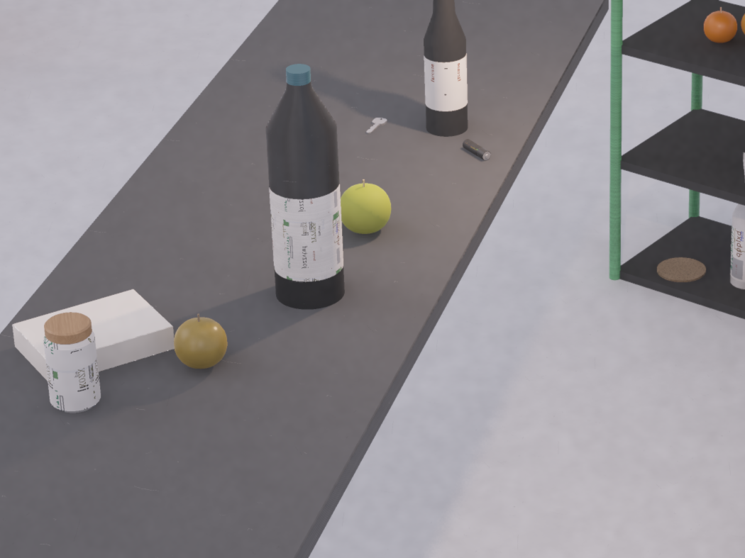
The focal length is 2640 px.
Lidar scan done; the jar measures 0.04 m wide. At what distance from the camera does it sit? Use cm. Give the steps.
Physical size ~ 4.0 cm (as stated)
Opposite edges: (46, 364), (96, 359)
Size in pixels = sqrt((96 - 46)**2 + (364 - 359)**2) = 50 px
Depth = focal length * physical size / size in pixels = 2640 * 4.0 / 50 = 211.2 cm
